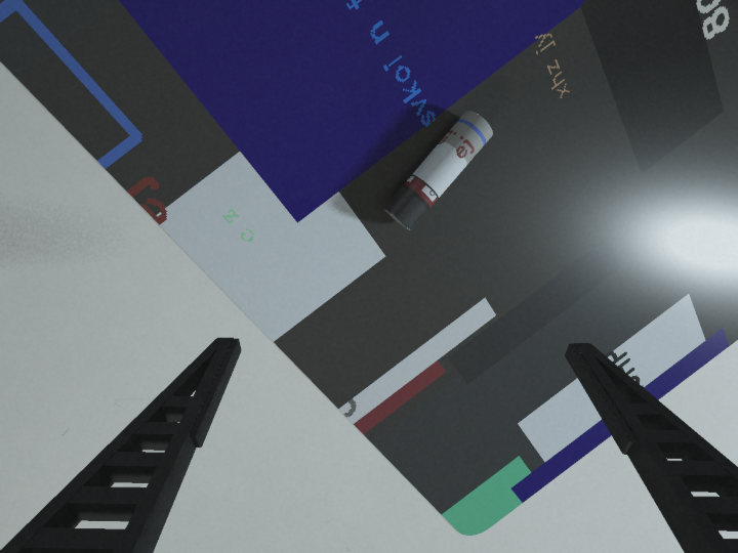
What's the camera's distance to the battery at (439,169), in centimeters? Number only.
14.9
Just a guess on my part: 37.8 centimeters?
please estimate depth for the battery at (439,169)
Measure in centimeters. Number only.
14.9
